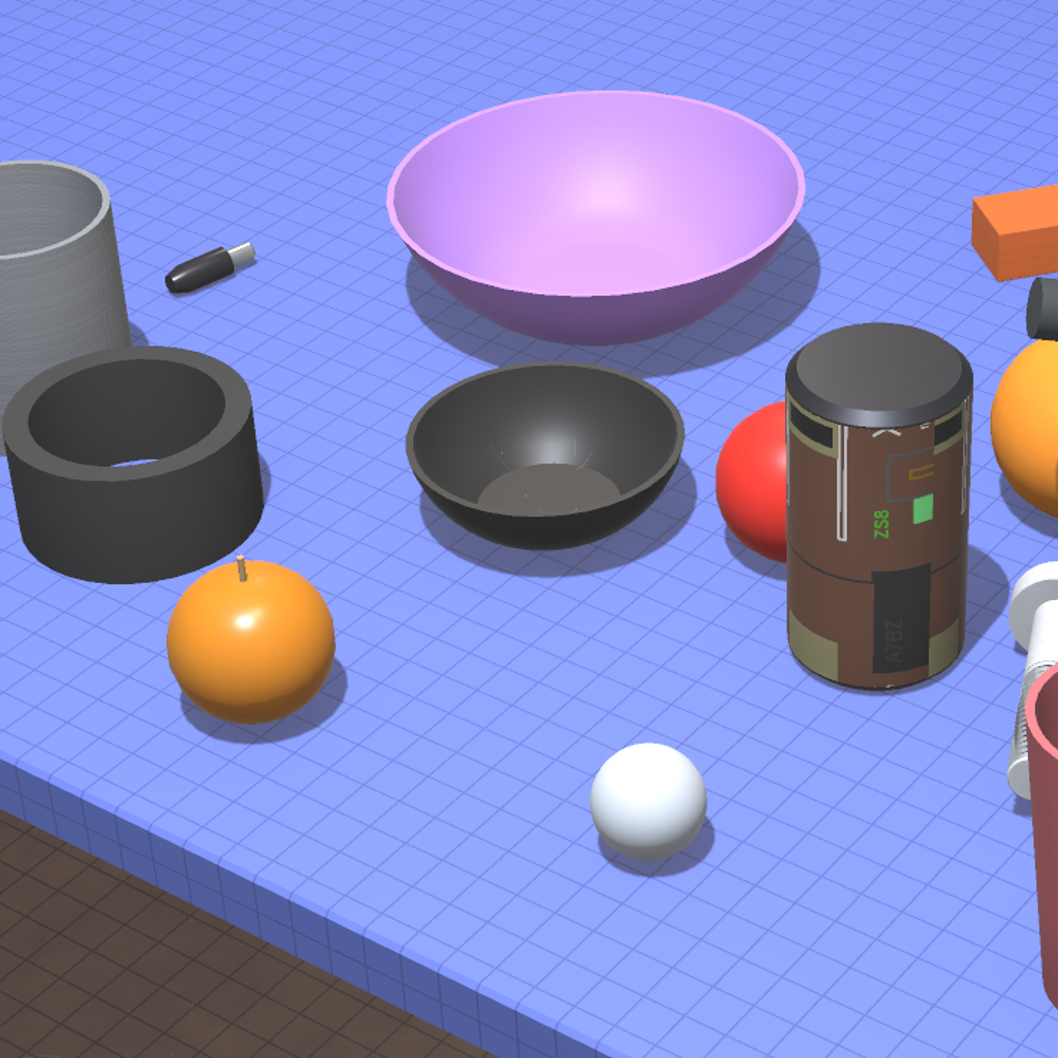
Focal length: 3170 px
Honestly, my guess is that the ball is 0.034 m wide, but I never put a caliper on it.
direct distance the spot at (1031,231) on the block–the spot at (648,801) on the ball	0.422 m
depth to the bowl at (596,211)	1.425 m
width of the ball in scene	0.039 m
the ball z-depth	1.057 m
